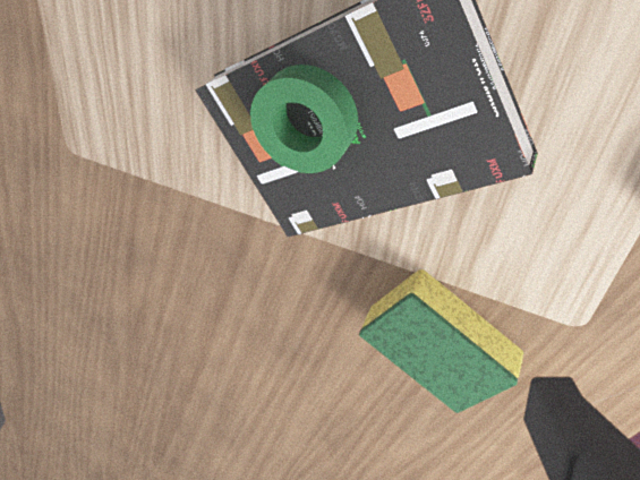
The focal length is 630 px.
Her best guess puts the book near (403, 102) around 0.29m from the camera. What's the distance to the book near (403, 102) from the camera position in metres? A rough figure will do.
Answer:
0.35
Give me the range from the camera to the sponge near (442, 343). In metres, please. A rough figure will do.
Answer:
0.44
